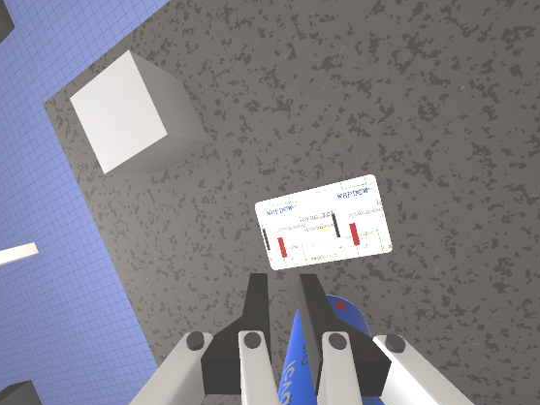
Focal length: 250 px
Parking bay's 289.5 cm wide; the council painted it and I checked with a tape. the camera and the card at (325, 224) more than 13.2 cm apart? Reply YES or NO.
YES

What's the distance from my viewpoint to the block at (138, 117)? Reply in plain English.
About 14 cm.

